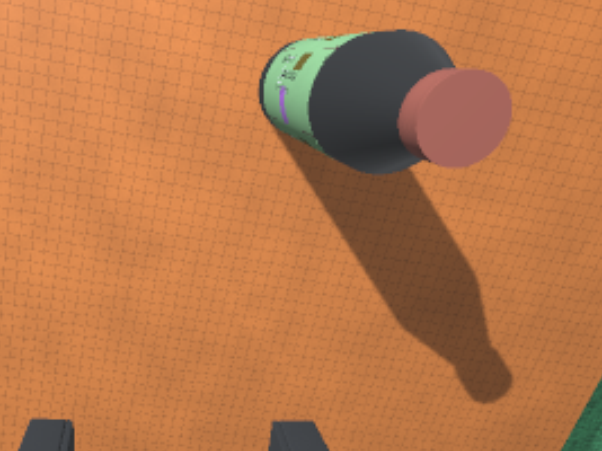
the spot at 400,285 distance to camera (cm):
41.9
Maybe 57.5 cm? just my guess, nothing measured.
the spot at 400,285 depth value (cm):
41.9
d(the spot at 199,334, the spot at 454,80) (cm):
26.4
